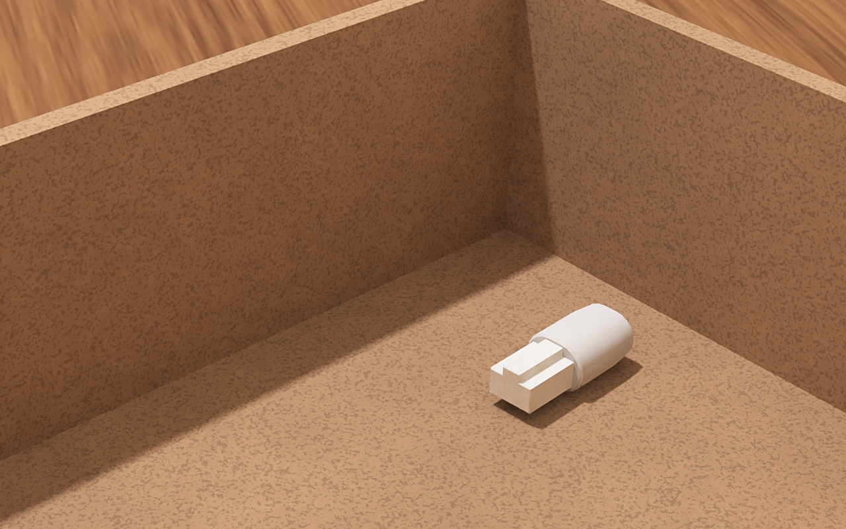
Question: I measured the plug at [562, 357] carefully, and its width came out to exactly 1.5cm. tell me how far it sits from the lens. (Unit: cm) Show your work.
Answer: True size ≈ 1.5 cm (from the question)
Edge pixels: (542, 330), (577, 388)
Apparent size = √((577 - 542)² + (388 - 330)²) = 68 px
Focal length ≈ 1860 px
Depth = focal length × true size / apparent size = 1860 × 1.5 / 68 = 41.0 cm
